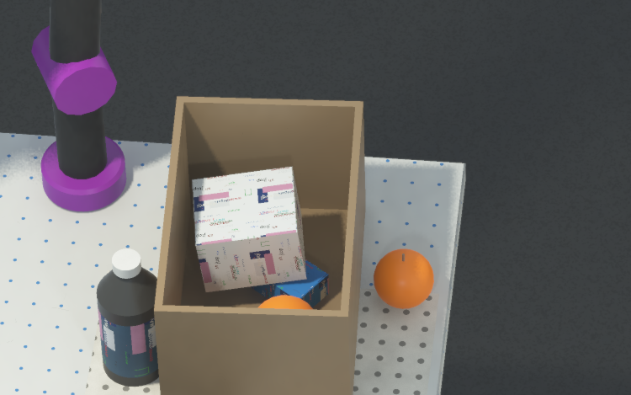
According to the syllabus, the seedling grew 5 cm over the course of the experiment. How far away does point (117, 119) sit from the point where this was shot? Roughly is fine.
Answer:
~608 cm
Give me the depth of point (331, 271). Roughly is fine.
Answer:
~499 cm
